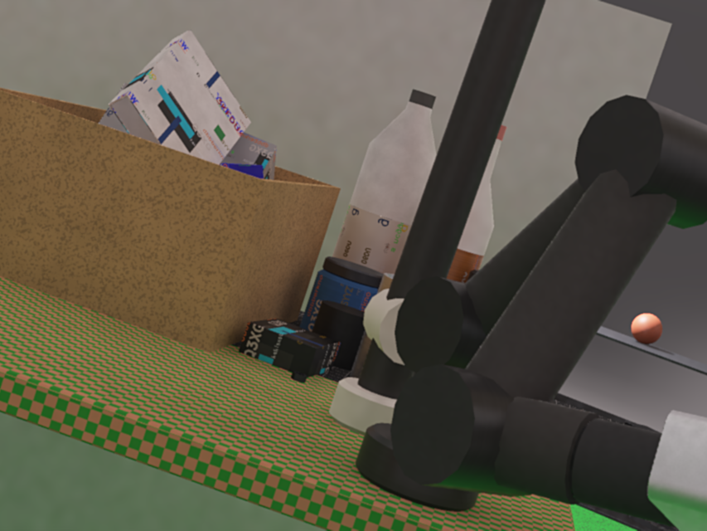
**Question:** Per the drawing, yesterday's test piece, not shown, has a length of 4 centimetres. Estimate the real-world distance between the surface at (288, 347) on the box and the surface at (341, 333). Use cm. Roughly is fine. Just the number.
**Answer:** 12

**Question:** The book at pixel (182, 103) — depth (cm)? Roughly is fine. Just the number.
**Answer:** 147

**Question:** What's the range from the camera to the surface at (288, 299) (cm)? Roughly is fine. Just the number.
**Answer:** 159

